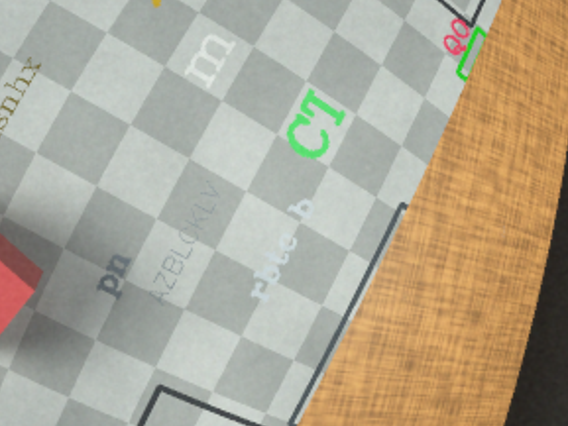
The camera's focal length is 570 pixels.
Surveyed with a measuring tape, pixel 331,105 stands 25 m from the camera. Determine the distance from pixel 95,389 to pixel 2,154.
about 10.5 centimetres

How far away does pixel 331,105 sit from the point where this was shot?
That 25 m doesn't fit this picture. I'd estimate 25.4 centimetres.

